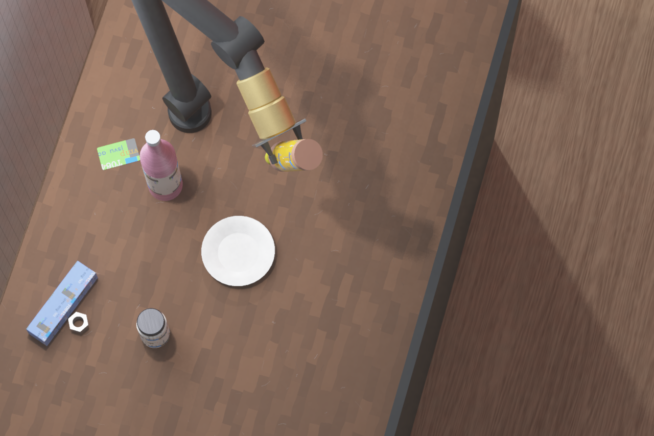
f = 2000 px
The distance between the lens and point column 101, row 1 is 5.53 m.
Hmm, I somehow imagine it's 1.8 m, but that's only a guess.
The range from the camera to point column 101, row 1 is 5.53 m.
